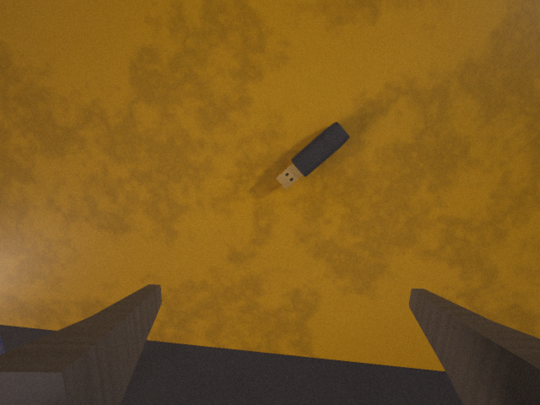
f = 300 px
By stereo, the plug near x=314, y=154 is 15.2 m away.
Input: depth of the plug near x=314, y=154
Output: It looks closer to 15.2 cm, so I'd double-check that 15.2 m.
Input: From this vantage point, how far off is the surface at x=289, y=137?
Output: About 16.3 cm.
